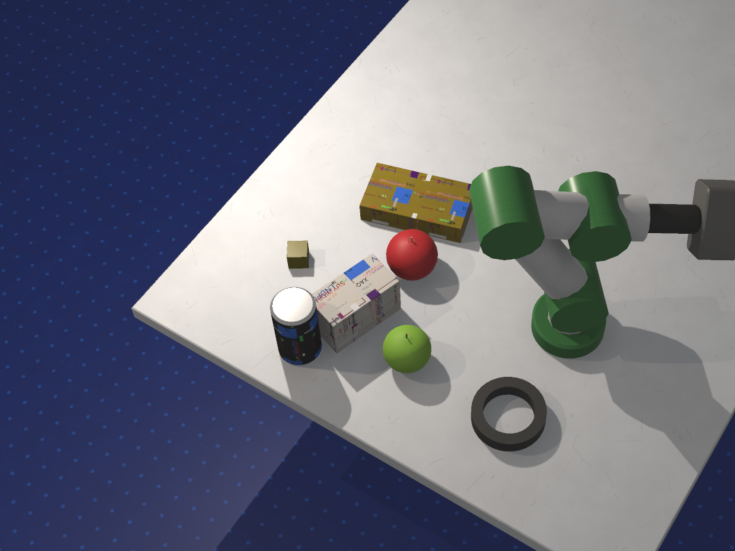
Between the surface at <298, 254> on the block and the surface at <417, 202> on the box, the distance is 21 centimeters.
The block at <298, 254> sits 200 centimeters from the camera.
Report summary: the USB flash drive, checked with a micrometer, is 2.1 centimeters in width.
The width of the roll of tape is 11 centimeters.
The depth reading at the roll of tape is 183 centimeters.
